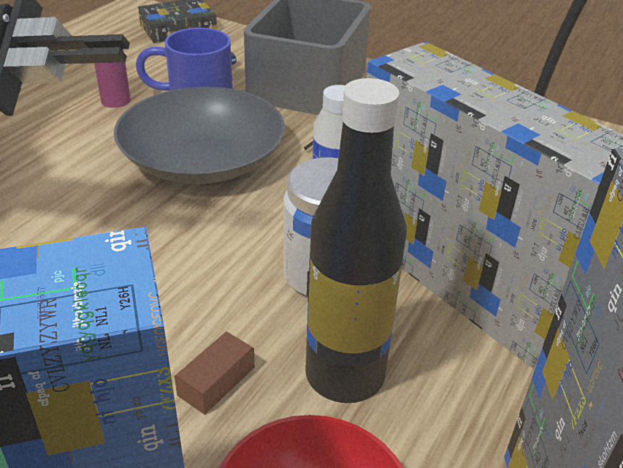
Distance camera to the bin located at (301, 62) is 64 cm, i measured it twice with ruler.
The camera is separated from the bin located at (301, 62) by 64 cm.
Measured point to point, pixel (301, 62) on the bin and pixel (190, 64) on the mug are 9.9 cm apart.
